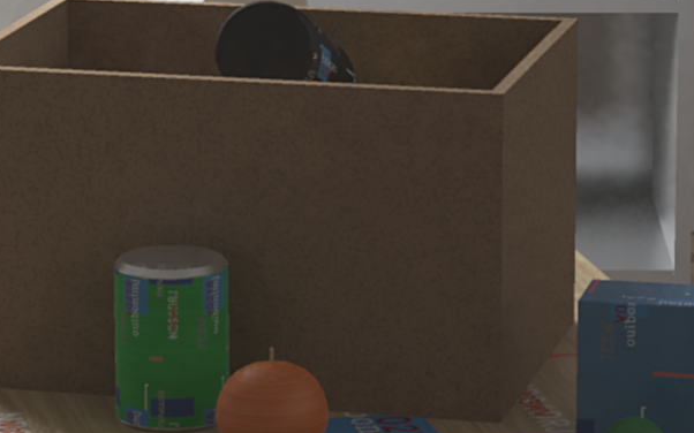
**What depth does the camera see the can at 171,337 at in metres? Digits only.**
2.74

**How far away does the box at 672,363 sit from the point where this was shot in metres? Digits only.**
2.7

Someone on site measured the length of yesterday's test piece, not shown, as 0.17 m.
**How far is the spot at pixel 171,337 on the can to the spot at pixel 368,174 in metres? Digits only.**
0.17

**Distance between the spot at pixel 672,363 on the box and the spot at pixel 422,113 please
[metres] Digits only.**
0.23

